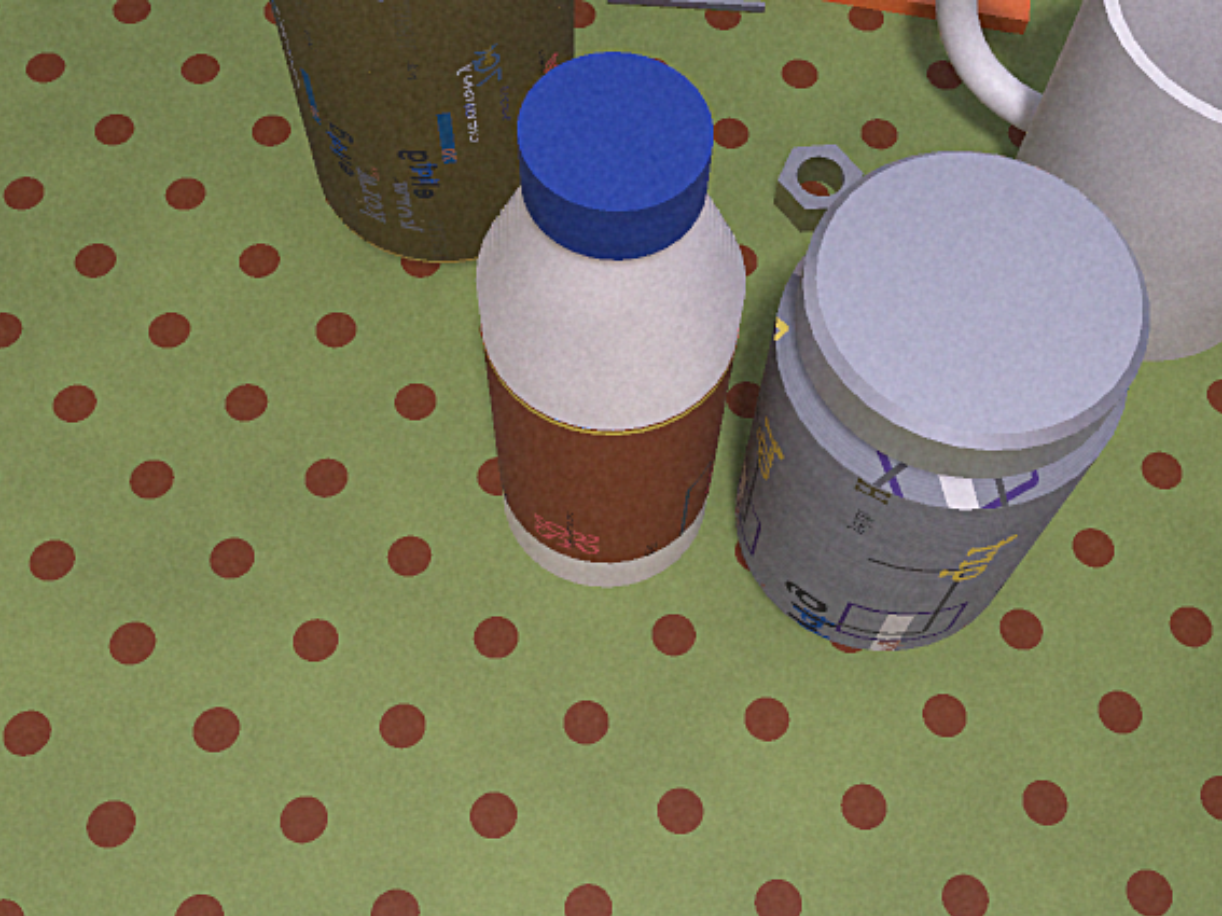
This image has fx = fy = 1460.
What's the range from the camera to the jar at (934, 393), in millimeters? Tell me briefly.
Around 240 millimeters.
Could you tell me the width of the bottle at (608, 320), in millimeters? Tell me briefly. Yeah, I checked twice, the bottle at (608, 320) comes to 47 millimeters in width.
47 millimeters, going by the figure you gave.
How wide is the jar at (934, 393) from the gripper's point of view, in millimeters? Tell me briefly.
64 millimeters wide.
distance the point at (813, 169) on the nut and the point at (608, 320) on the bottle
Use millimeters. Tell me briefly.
I get 165 millimeters.
